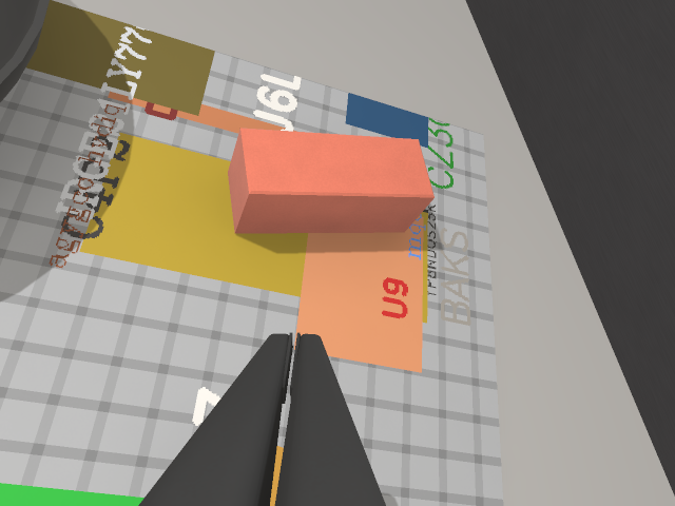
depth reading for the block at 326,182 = 9.6 inches
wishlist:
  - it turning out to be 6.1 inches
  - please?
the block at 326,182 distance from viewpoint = 9.6 inches
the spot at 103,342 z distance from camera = 8.7 inches
